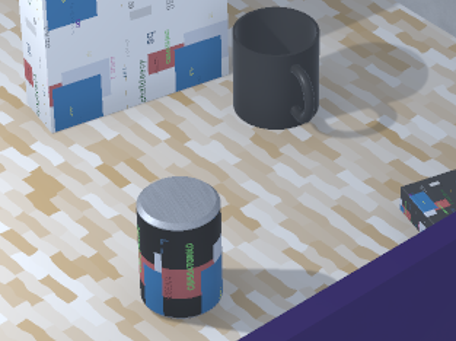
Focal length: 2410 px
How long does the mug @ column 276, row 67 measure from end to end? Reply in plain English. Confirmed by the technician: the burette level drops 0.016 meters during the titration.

Estimated 0.12 meters.

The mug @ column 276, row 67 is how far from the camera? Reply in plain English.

The mug @ column 276, row 67 sits about 2.32 meters away.

